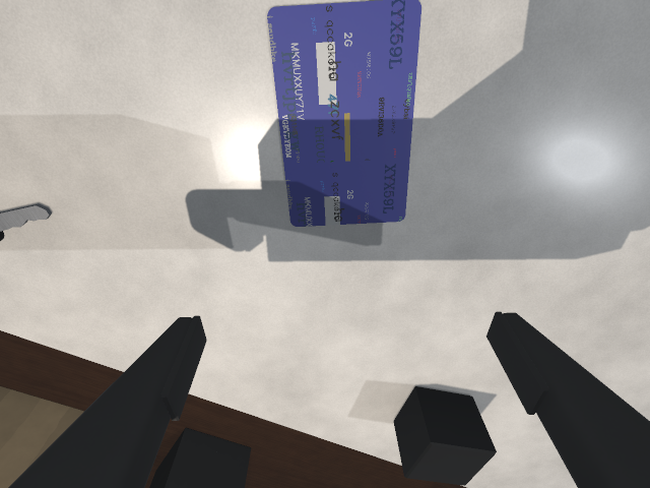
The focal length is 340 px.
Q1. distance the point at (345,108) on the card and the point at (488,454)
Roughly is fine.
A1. 0.2 metres or so.

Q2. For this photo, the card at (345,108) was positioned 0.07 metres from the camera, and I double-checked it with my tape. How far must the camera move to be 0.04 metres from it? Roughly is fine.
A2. That would be 0.03 metres.

